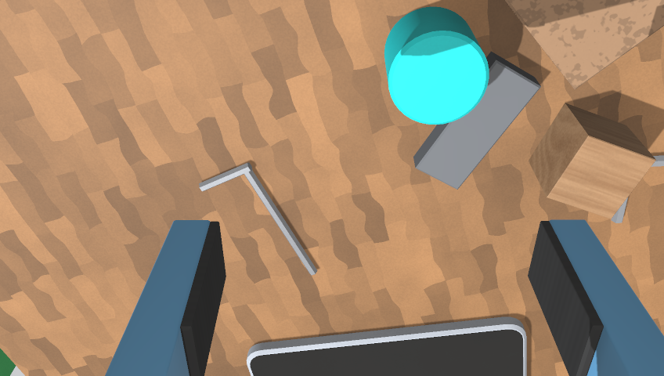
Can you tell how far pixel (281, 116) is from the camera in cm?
Pixel (281, 116) has a depth from the camera of 24cm.

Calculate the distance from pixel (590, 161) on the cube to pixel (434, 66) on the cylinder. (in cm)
Between pixel (590, 161) on the cube and pixel (434, 66) on the cylinder, the distance is 7cm.

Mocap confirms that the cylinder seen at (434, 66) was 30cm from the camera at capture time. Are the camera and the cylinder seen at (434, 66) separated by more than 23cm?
Yes

